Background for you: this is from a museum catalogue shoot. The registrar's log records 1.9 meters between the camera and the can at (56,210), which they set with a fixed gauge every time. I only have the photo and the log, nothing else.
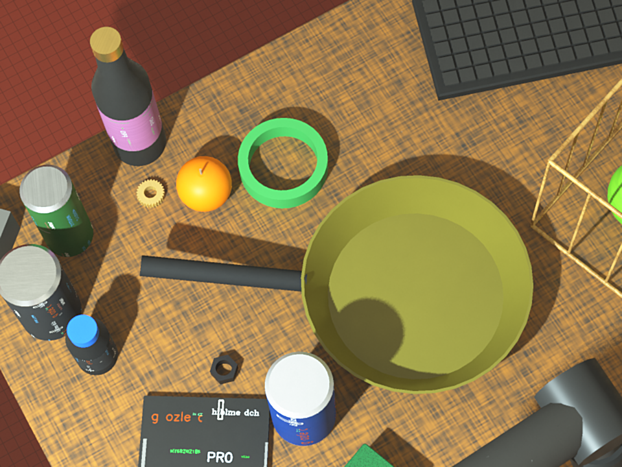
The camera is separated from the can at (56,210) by 1.9 meters.
